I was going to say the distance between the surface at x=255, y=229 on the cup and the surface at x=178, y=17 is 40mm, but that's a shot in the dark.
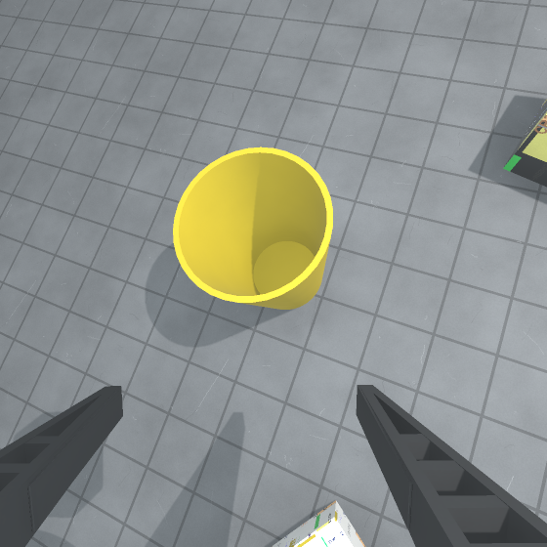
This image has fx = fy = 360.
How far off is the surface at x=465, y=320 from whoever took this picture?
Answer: Approx. 236mm.
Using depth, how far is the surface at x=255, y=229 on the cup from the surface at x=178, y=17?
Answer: Approx. 265mm.
